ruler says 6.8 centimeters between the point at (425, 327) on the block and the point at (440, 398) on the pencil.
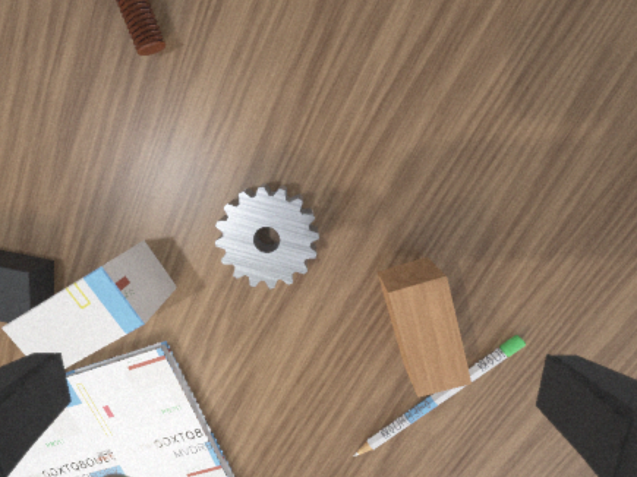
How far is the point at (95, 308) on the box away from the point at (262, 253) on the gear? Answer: 8.3 centimeters
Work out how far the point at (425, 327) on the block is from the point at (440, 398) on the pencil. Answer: 6.8 centimeters
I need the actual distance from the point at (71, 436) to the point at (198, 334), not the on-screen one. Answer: 11.3 centimeters
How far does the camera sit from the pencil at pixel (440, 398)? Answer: 23.7 centimeters
